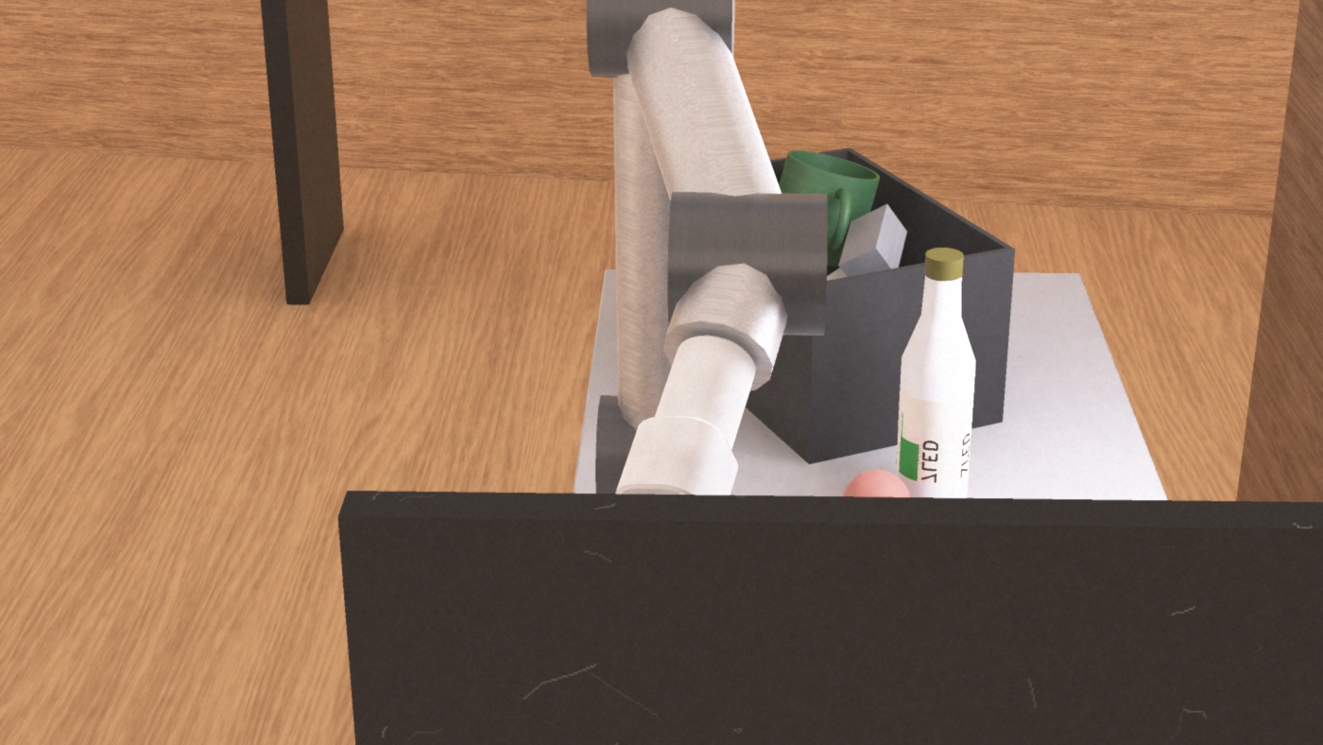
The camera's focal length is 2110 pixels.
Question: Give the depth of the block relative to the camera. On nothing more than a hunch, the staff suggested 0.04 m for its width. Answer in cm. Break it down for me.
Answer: Actual size ≈ 5.2 cm
Endpoints: (847, 235), (902, 249)
Apparent size = √((902 − 847)² + (249 − 235)²) = 57 px
Depth = focal length × actual size ÷ apparent size = 2110 × 5.2 ÷ 57 = 192.5 cm
